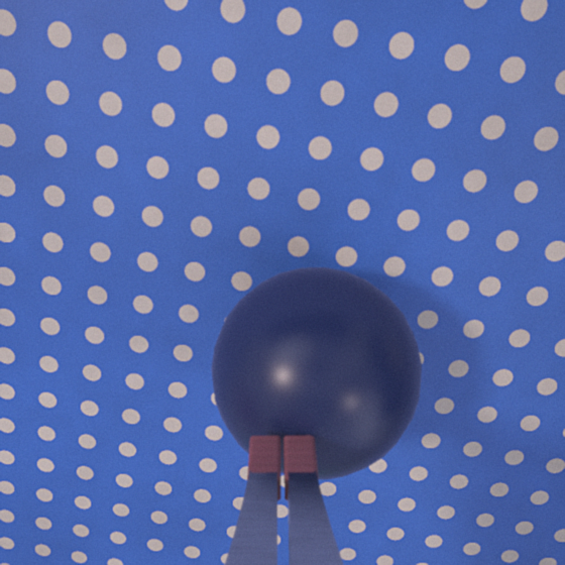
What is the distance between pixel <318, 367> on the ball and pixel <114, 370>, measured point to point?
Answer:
11 centimeters
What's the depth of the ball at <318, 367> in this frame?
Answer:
14.2 centimeters
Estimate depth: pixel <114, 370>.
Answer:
21.9 centimeters
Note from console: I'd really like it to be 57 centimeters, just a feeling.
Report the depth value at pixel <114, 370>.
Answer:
21.9 centimeters
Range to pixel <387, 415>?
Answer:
14.8 centimeters
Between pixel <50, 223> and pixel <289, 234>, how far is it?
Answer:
8.7 centimeters
